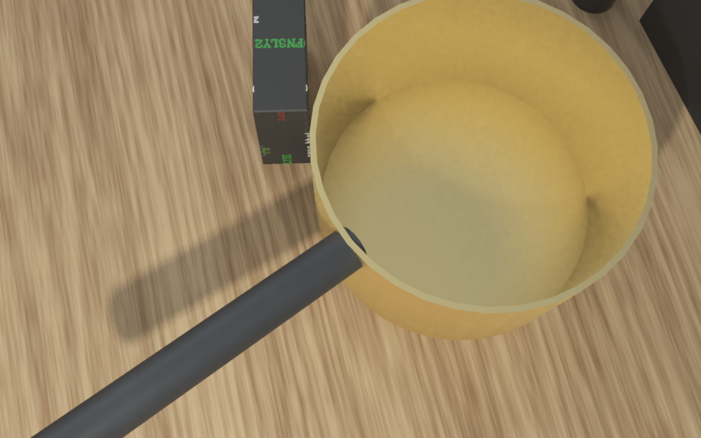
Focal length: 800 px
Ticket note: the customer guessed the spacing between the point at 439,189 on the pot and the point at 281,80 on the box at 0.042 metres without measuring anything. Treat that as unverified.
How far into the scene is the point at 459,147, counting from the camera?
0.487 metres
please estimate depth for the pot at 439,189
0.479 metres
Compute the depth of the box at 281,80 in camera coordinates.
0.419 metres
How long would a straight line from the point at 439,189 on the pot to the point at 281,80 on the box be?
0.12 metres
